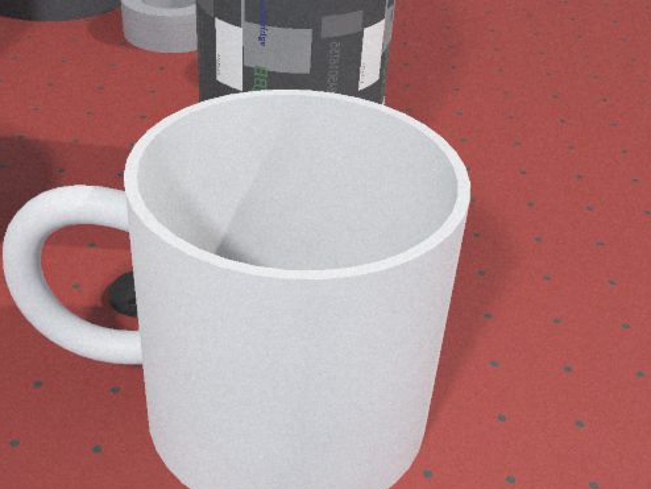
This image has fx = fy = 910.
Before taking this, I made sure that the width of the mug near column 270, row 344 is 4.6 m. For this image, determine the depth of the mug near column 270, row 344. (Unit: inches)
It's about 8.1in away.
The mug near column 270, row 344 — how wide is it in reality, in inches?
About 4.6in, going by the photo. Is 4.6 m a typo?
